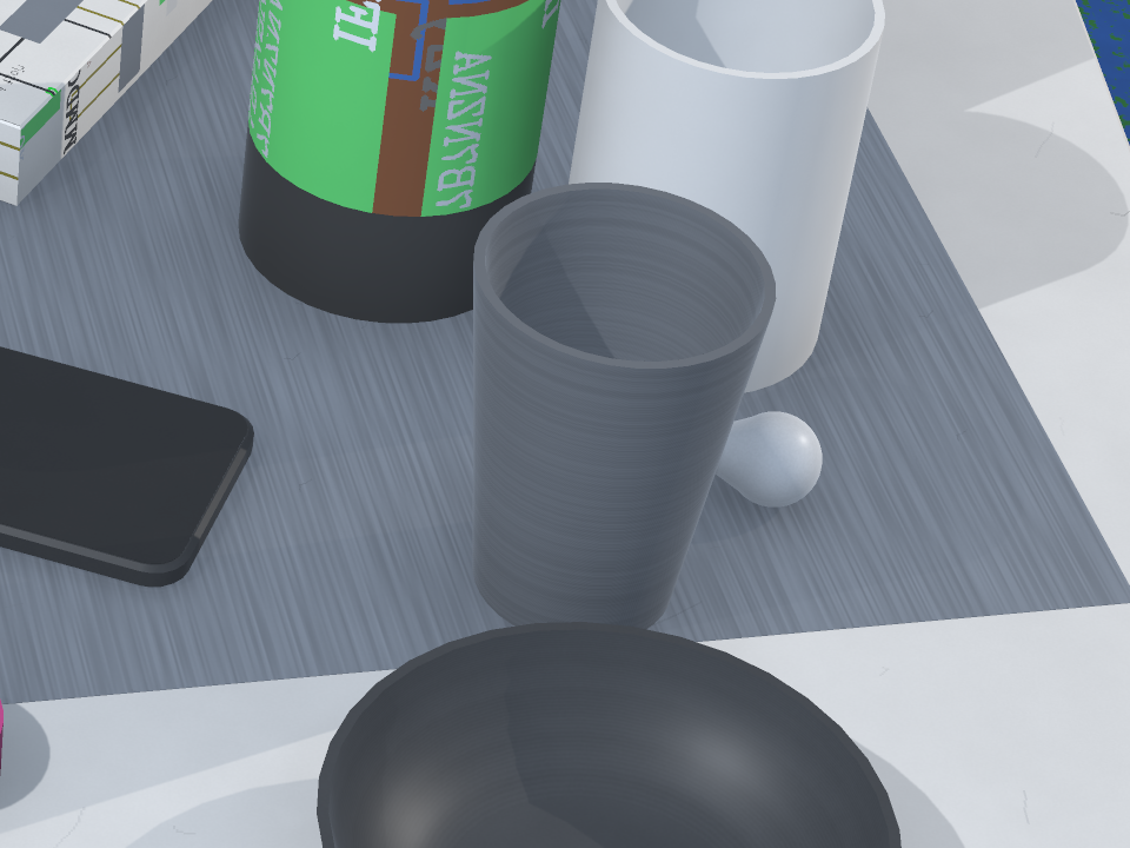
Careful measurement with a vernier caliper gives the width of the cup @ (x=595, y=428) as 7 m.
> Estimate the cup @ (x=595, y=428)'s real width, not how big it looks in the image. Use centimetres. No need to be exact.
I think there's been a mix-up: it looks like 7 centimeters, not 7 m.
